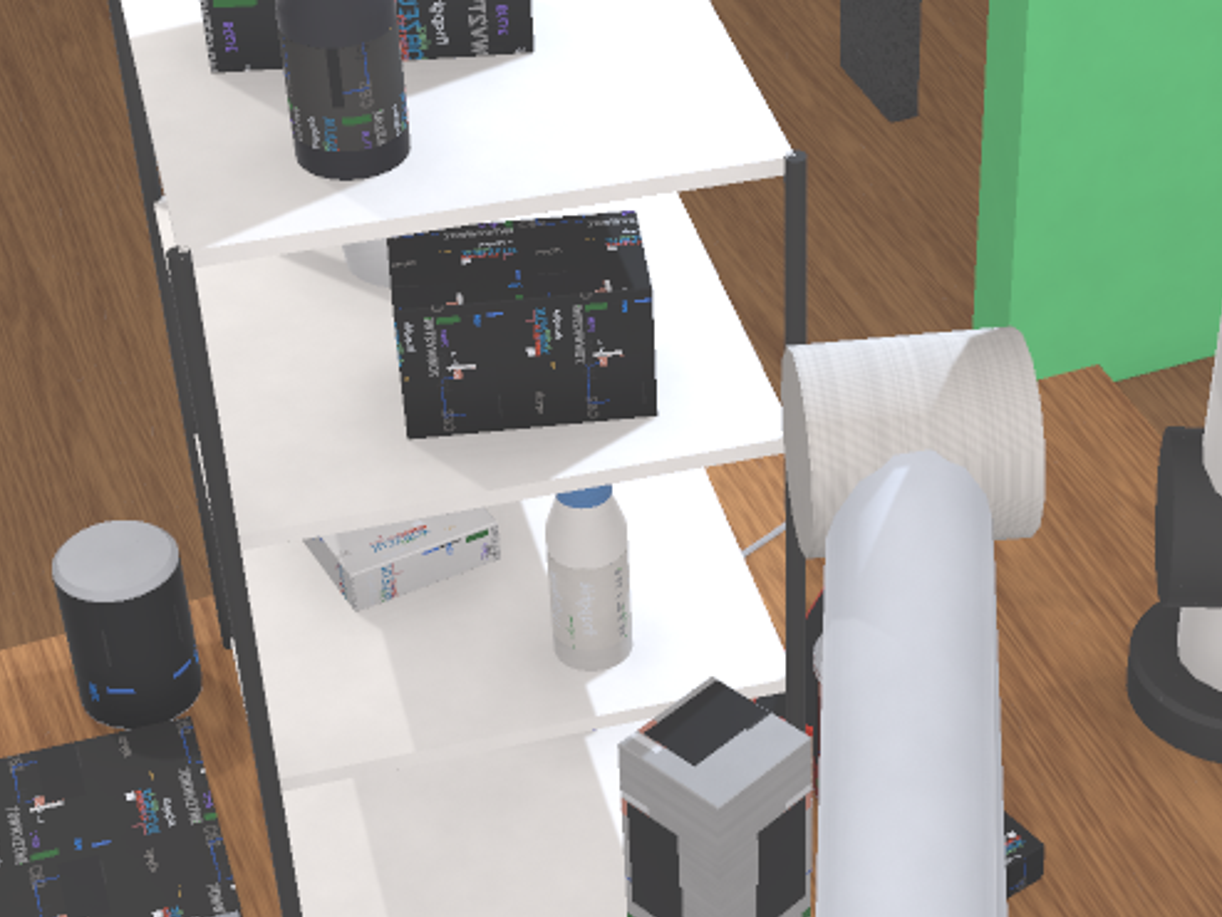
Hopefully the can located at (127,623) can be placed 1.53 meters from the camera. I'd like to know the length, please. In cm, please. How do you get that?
Distance from the camera ≈ 166.8 cm
Edges: (106, 524), (151, 722)
Size in pixels = √((151 − 106)² + (722 − 524)²) = 203 px
Focal length ≈ 2790 px
Real size = distance from the camera × size in pixels ÷ focal length = 166.8 × 203 ÷ 2790 = 12.1 cm
